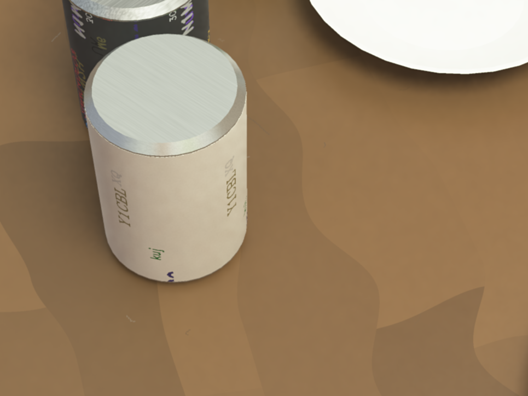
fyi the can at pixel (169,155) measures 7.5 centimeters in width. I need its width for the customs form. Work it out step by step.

Actual size: about 7.5 cm (given)
No estimate is needed, so the answer is 7.5 cm.
